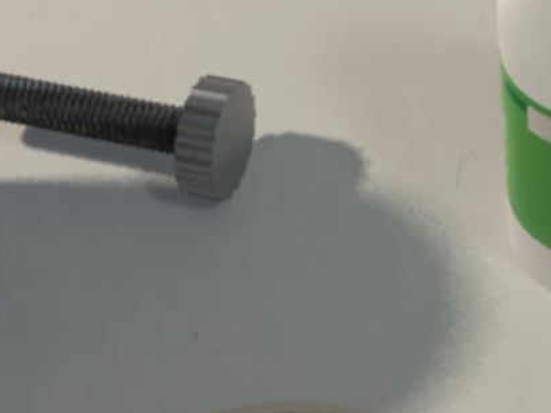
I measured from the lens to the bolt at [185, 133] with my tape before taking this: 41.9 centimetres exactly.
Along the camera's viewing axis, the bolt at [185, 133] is 41.9 centimetres out.
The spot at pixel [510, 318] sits 40.8 centimetres from the camera.
